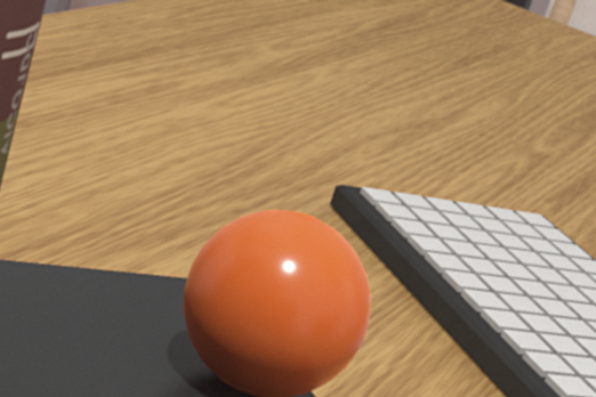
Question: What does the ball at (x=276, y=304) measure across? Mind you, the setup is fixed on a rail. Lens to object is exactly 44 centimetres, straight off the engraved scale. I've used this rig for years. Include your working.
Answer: Distance = 44.0 cm, as given
Endpoints: (211, 238), (343, 369)
Apparent size = sqrt((343 - 211)**2 + (369 - 238)**2) = 186 px
Focal length ~ 1520 px
True size = distance * apparent size / focal length = 44.0 * 186 / 1520 = 5.4 cm
